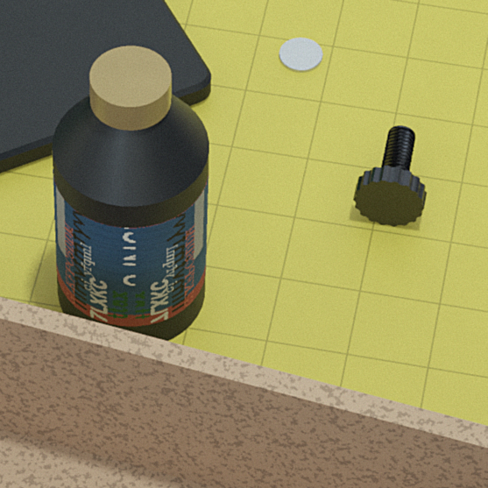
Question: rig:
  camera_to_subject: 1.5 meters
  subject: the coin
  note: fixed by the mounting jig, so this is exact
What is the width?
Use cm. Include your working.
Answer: Depth = 150.0 cm (given)
Edge pixels: (279, 55), (321, 55)
Apparent span = 321 - 279 = 42 px
Focal length: about 2890 px
Physical span = depth * apparent span / focal length = 150.0 * 42 / 2890 = 2.2 cm
